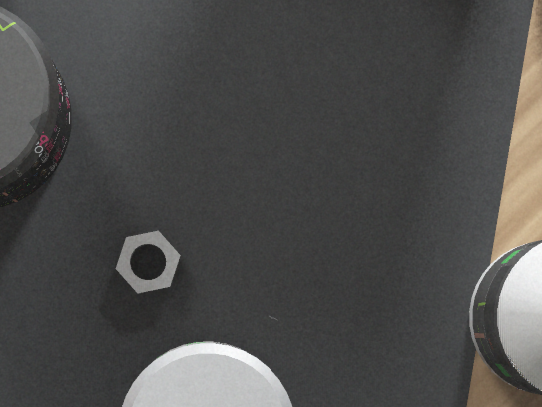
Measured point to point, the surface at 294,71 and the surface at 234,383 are 180 mm apart.
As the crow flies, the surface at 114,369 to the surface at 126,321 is 22 mm.
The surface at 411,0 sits 1280 mm from the camera.
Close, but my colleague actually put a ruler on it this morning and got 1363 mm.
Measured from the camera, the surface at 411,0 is 1363 mm away.
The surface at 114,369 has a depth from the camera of 1352 mm.
